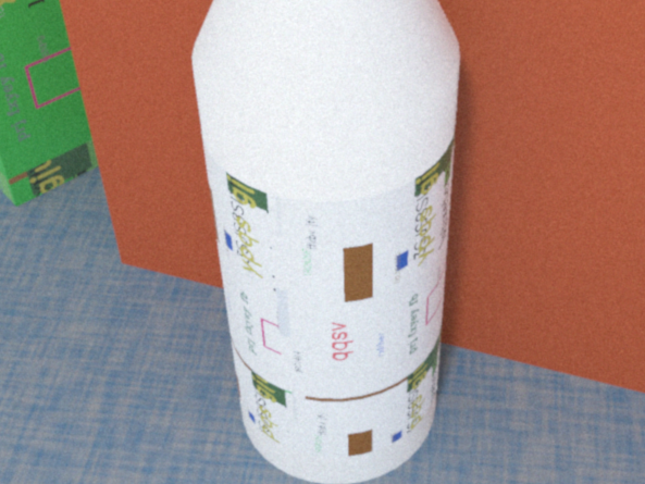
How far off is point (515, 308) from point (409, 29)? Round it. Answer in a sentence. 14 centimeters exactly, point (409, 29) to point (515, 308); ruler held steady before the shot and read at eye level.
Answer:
It's 14 centimeters, as stated.
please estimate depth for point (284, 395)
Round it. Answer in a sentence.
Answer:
The depth is 31 centimeters.
